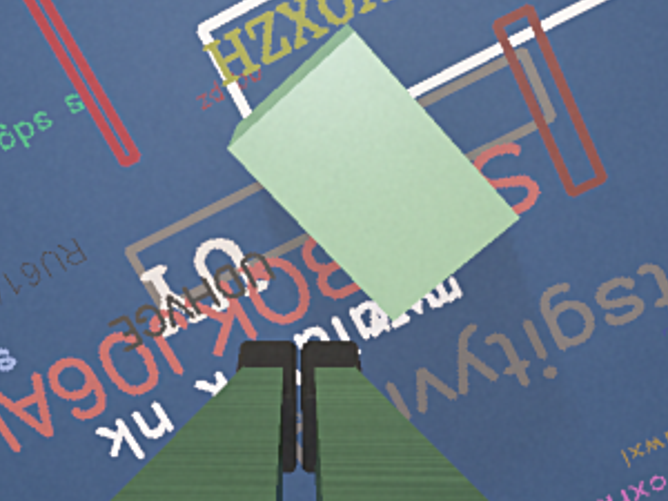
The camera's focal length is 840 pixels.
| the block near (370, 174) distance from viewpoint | 0.252 metres |
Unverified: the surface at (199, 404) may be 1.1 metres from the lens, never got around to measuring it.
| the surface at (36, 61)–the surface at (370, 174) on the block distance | 0.121 metres |
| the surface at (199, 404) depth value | 0.319 metres |
